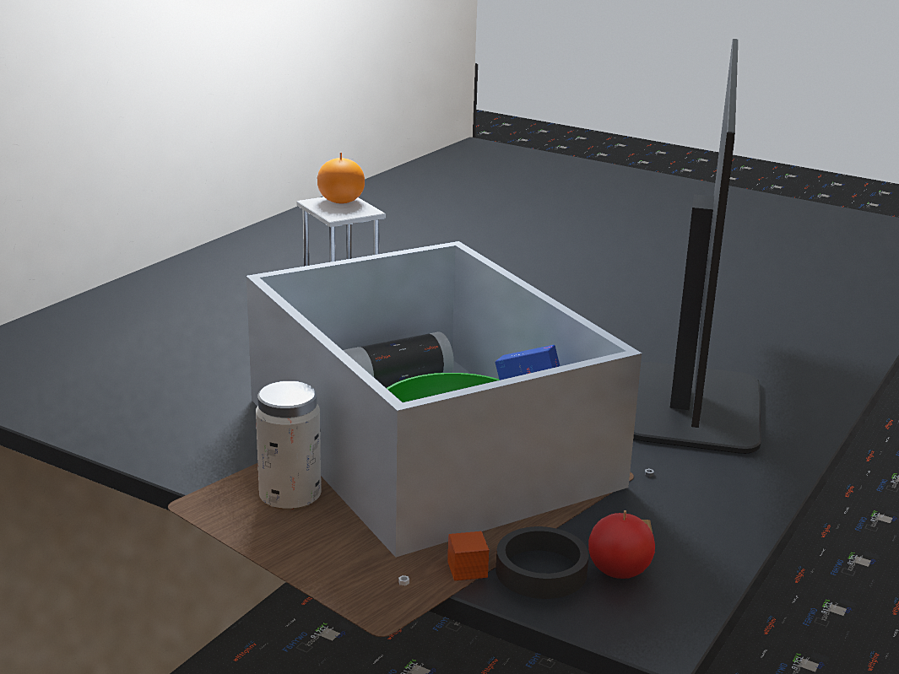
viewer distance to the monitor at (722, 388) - 1.64 m.
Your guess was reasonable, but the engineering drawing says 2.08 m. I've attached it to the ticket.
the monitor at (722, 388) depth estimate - 2.08 m.
